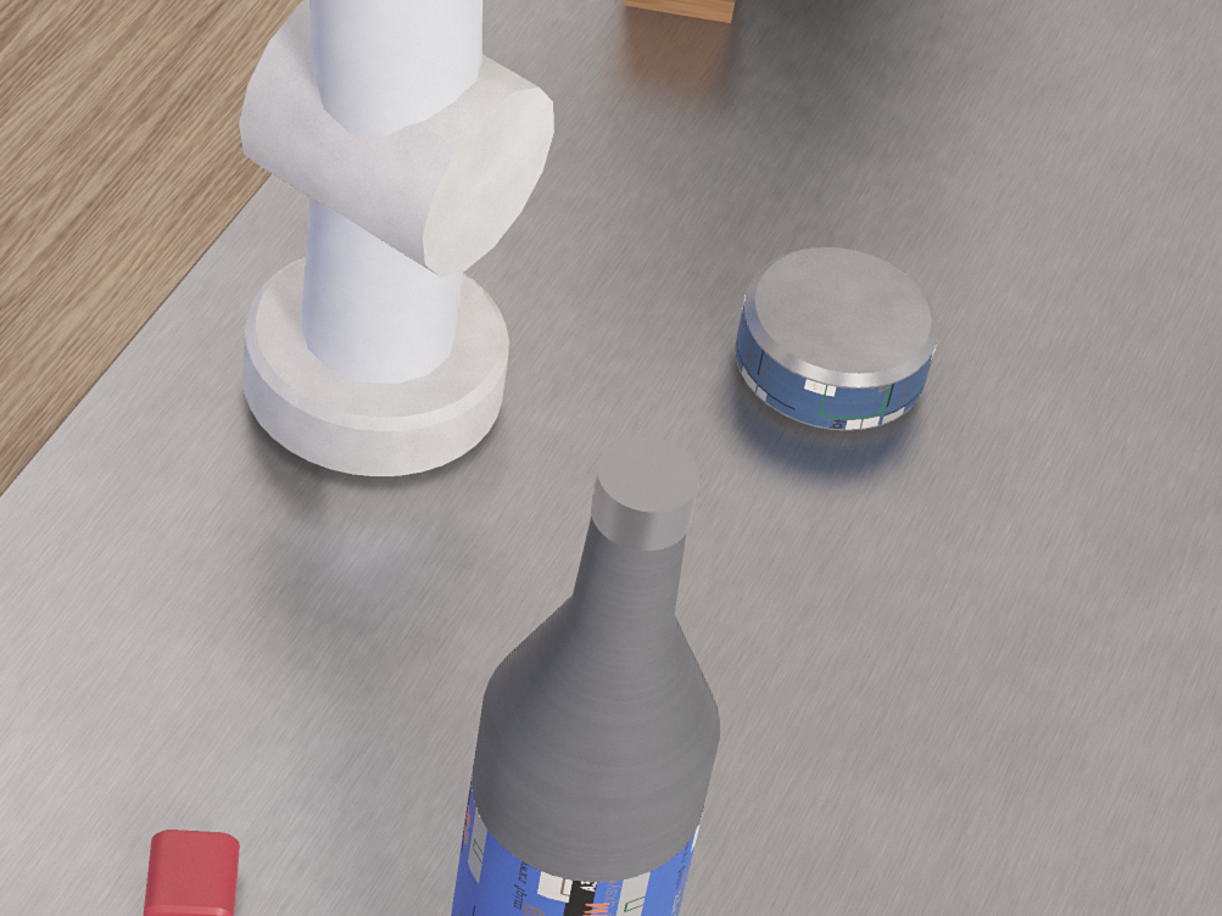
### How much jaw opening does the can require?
approximately 3.3 inches

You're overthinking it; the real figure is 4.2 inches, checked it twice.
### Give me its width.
4.2 inches

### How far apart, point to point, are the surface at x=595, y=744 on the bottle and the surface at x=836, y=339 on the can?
approximately 21 inches

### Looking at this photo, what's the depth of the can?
approximately 69.3 inches

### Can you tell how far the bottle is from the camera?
approximately 49.8 inches

